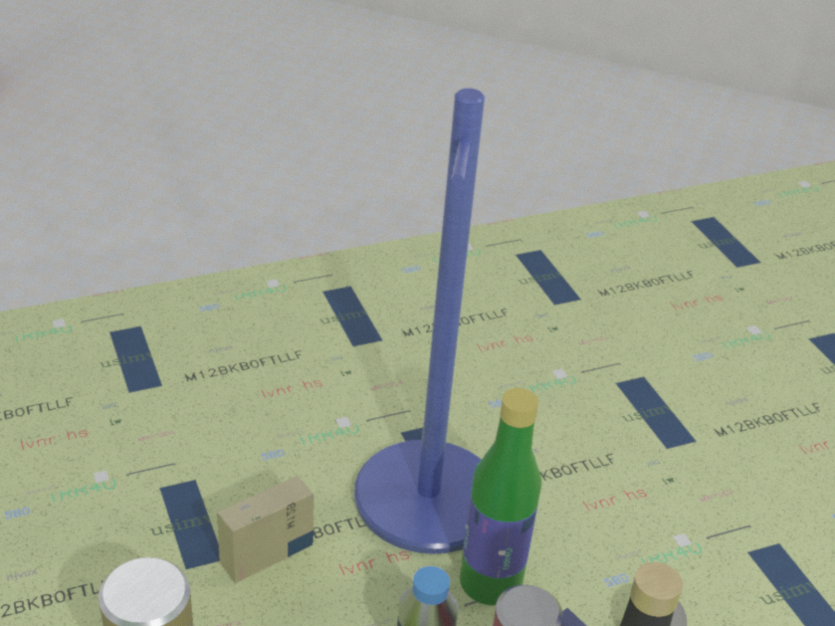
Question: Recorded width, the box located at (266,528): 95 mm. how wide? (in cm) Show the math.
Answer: Physical span = 9.5 cm, as given
Answer: 9.5 cm
